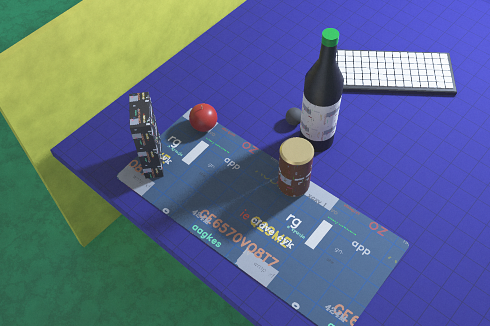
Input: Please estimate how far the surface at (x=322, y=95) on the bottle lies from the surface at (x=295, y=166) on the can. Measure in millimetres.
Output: around 146 millimetres
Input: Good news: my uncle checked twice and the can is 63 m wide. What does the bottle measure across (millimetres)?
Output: around 74 millimetres
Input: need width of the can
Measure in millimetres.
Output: About 63 millimetres, going by the photo. Is 63 m a typo?
